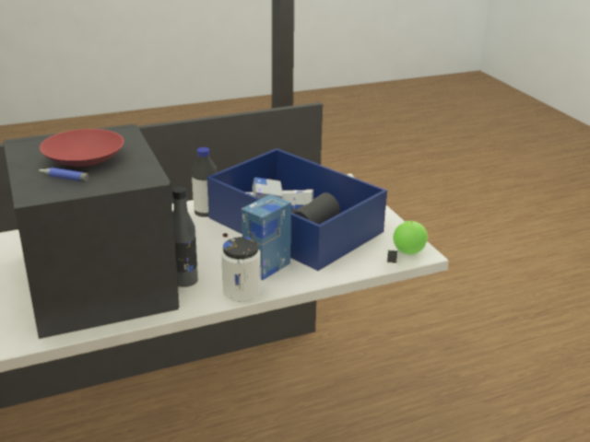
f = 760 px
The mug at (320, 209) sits 186cm from the camera.
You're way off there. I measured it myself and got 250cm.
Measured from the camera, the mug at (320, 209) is 250cm away.
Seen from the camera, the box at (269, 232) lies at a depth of 229cm.
